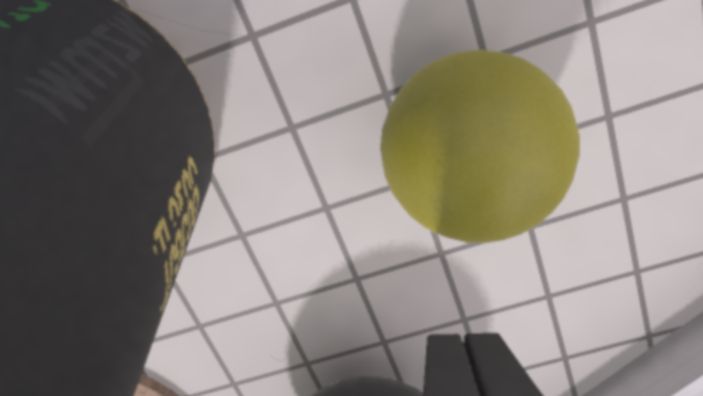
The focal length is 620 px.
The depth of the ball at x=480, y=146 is 0.111 meters.
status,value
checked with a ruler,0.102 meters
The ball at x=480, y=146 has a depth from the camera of 0.102 meters.
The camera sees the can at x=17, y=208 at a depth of 0.062 meters.
